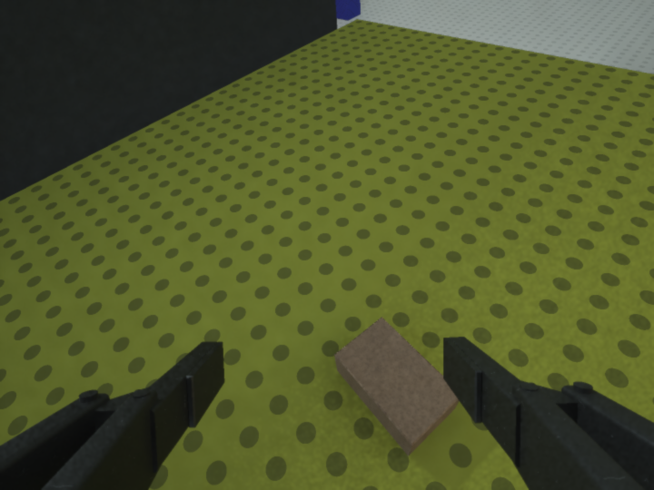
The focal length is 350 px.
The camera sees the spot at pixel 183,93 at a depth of 55.2 cm.
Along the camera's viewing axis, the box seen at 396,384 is 19.7 cm out.
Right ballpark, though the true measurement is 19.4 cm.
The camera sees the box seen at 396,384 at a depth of 19.4 cm.
